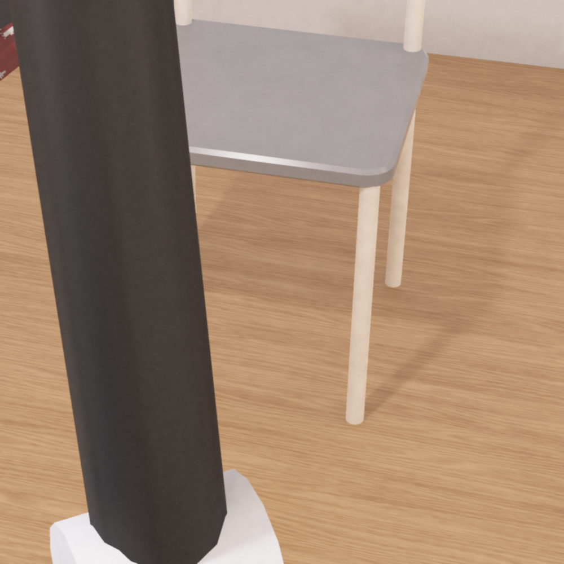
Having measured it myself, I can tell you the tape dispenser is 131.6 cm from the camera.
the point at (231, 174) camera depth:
270.6 cm
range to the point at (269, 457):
203 cm
